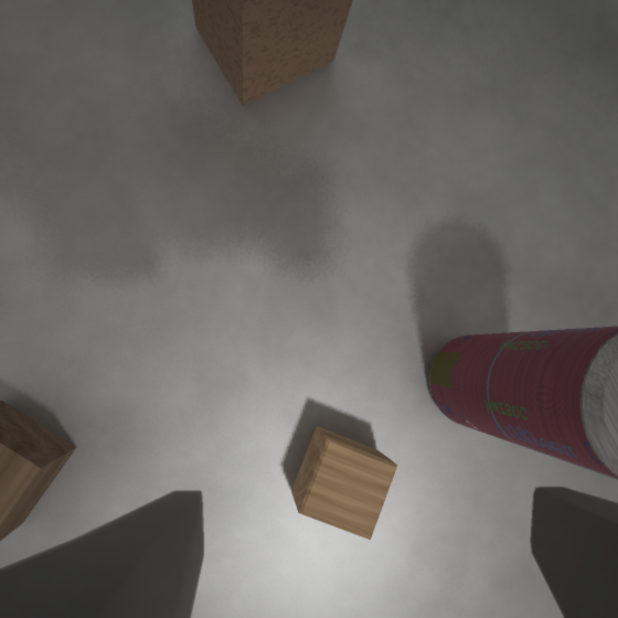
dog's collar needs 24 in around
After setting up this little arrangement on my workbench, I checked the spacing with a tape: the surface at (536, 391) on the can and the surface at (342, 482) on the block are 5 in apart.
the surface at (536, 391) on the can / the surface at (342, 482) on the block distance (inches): 5
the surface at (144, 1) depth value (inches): 13
